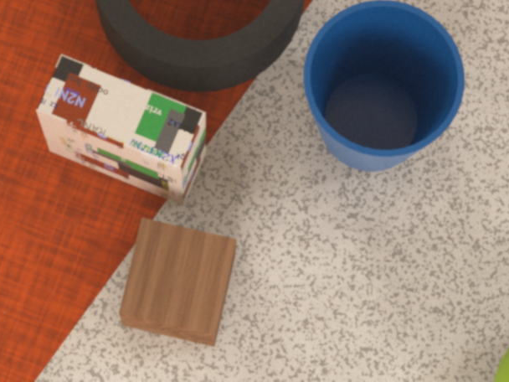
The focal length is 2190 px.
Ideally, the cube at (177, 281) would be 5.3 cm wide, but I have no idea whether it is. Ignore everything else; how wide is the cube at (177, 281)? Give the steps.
Distance ≈ 97.8 cm
Edges: (129, 270), (226, 293)
Apparent size = √((226 - 129)² + (293 - 270)²) = 100 px
Actual size = distance × apparent size / focal length = 97.8 × 100 / 2190 = 4.5 cm
